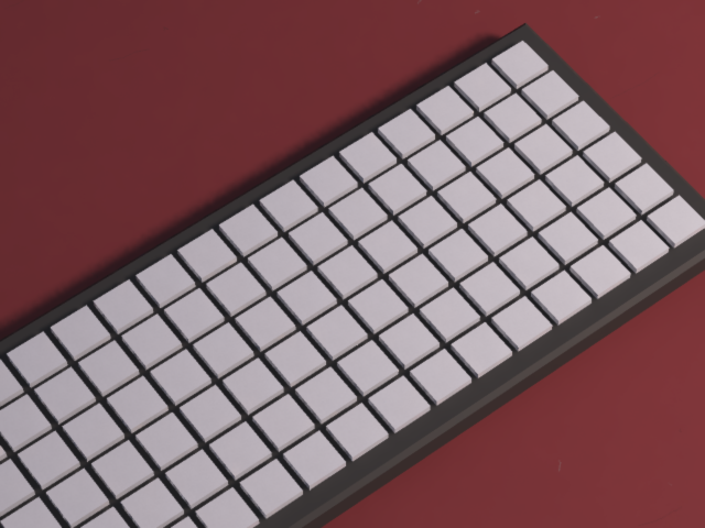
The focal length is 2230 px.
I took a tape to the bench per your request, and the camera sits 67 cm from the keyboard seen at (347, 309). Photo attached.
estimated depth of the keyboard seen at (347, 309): 67 cm
